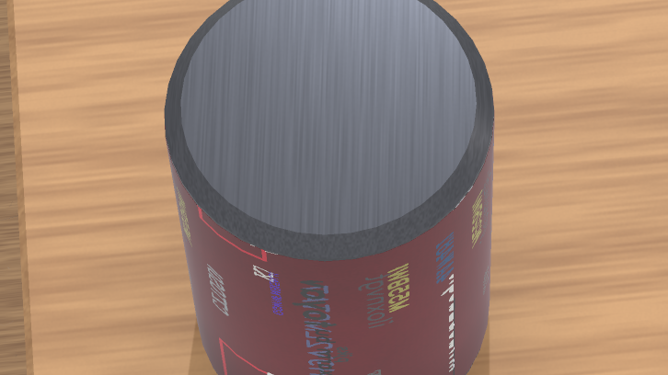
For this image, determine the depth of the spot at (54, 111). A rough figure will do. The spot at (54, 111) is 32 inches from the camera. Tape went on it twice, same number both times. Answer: You said it's 32 inches.
